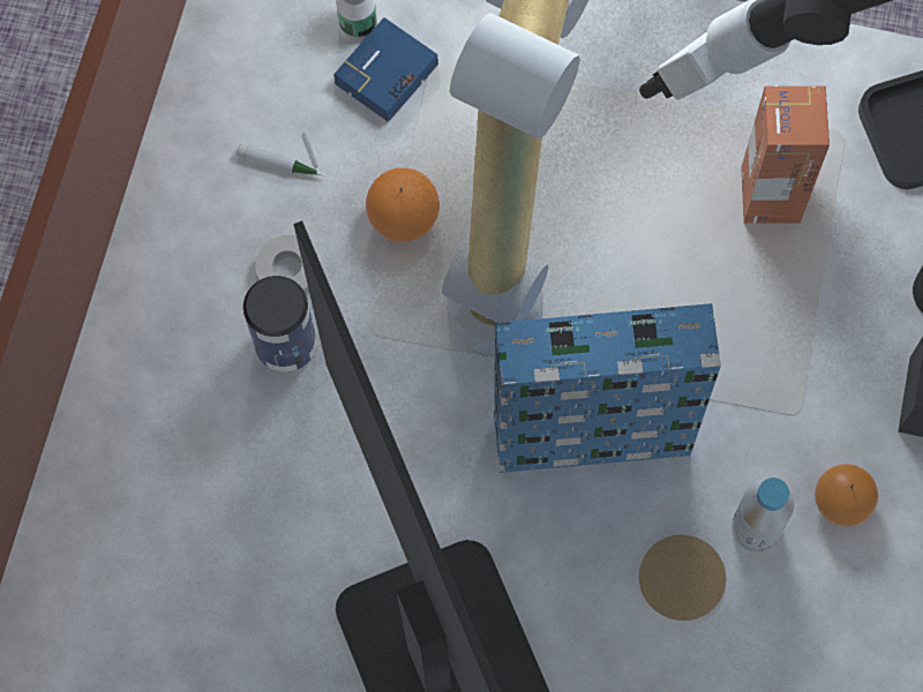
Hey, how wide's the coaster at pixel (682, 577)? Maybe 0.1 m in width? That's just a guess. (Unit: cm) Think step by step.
Distance: about 208.3 cm
Endpoints: (639, 577), (725, 577)
Apparent span = 725 - 639 = 86 px
Focal length: about 2040 px
True span = distance * apparent span / focal length = 208.3 * 86 / 2040 = 8.8 cm
